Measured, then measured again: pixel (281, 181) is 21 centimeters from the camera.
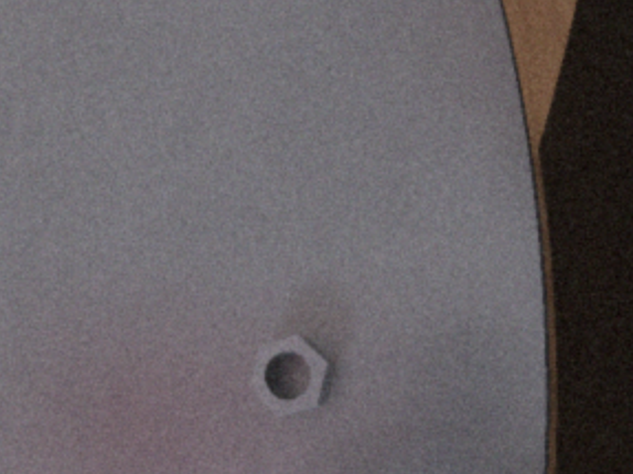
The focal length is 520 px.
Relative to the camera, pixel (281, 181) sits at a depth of 21 centimeters.
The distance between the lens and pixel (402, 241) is 19 centimeters.
